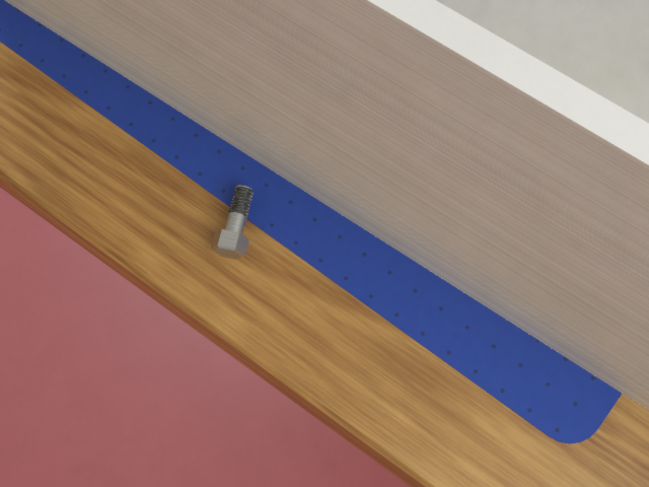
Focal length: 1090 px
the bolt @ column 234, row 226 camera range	43.7 cm
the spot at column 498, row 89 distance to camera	28.5 cm
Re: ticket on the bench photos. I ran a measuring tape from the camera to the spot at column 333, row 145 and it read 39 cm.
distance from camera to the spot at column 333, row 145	39 cm
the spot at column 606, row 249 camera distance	32.5 cm
